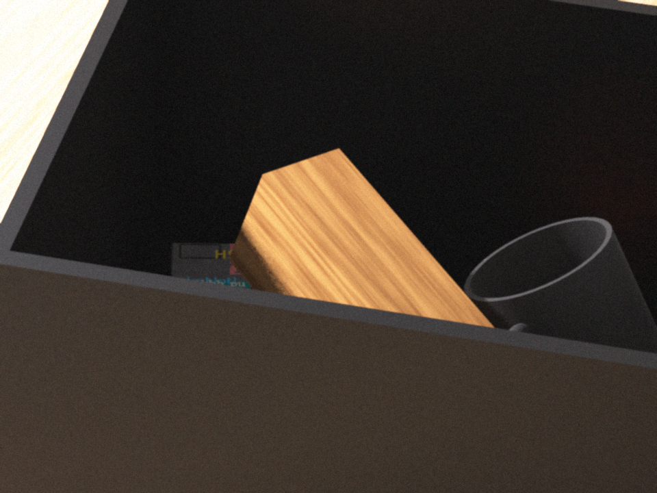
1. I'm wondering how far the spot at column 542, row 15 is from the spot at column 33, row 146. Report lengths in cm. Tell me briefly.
Roughly 39.5 cm in a straight line.
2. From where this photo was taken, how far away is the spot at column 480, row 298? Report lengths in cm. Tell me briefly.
Roughly 106.4 cm.
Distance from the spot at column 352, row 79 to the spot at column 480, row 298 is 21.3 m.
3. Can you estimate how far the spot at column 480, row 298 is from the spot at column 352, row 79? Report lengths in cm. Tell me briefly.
It looks closer to 21.3 cm, so I'd double-check that 21.3 m.
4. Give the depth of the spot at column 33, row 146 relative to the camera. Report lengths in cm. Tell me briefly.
Close to 140.1 cm.
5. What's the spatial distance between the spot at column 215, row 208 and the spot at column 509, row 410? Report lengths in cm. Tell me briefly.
It comes to 38.2 cm.
